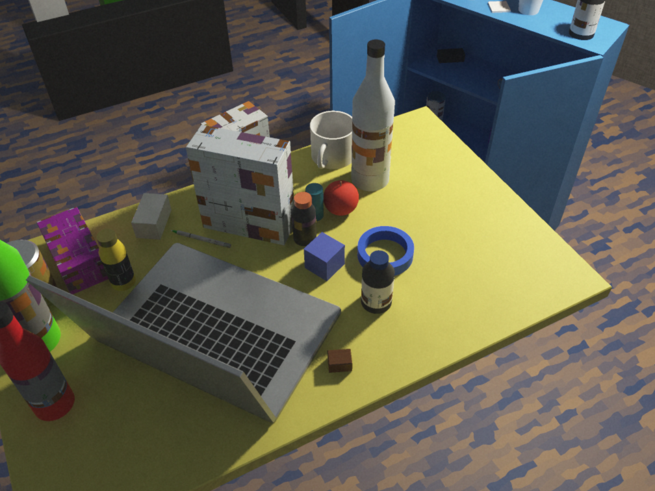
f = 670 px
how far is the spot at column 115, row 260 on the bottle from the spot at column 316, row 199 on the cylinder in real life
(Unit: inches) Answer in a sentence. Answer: They're about 14.4 inches apart.
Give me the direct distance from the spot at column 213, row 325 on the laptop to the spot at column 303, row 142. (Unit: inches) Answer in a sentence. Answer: I get 73.5 inches.
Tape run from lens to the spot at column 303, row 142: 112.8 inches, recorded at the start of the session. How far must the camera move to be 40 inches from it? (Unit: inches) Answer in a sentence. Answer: It works out to 72.8 inches.
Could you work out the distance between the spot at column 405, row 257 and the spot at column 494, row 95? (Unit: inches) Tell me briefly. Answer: 46.2 inches
